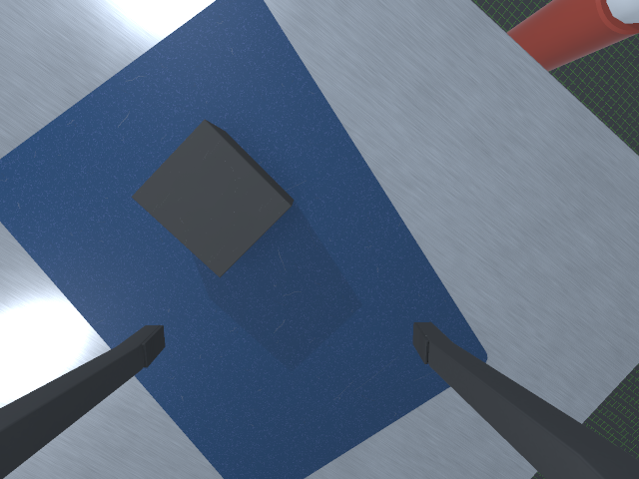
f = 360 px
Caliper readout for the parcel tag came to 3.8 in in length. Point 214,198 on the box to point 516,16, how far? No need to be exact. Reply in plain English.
Estimated: 48 in.

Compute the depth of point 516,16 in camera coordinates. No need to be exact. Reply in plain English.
Its depth is about 44 in.

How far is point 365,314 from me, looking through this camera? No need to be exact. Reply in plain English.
Its depth is about 19 in.

